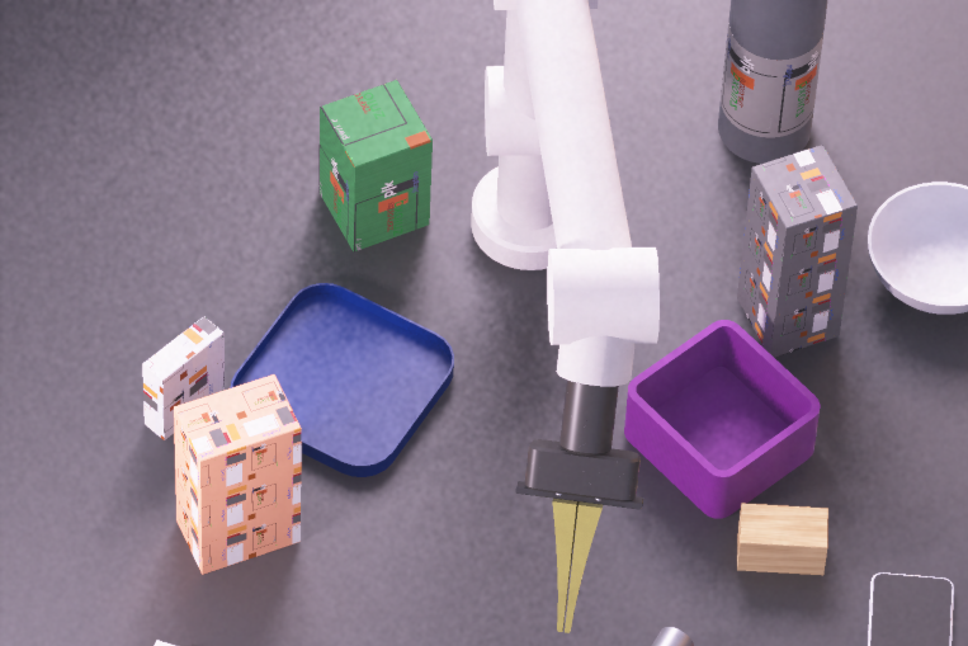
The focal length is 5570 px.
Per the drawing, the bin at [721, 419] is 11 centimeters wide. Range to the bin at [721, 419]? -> 366 centimeters
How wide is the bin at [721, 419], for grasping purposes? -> 11 centimeters
